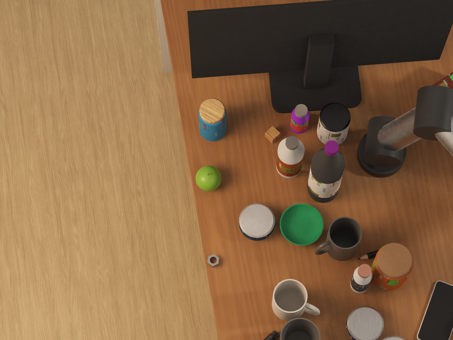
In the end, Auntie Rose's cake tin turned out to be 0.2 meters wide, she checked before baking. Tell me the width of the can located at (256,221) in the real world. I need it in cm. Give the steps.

Distance ~ 325.4 cm
Endpoints: (239, 221), (275, 221)
Span in the image = 275 - 239 = 36 px
Focal length ~ 1380 px
True span = distance * span in the image / focal length = 325.4 * 36 / 1380 = 8.5 cm
